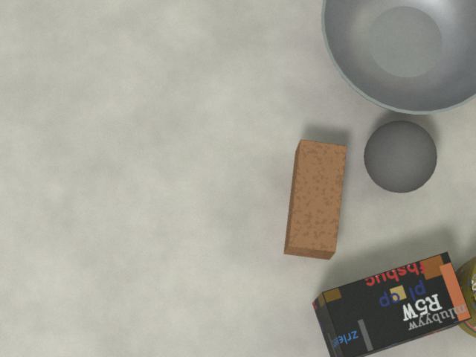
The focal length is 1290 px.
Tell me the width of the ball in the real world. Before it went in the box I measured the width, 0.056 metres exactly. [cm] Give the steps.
True size = 5.6 cm (as stated)
There's nothing to calculate: the width is 5.6 cm.
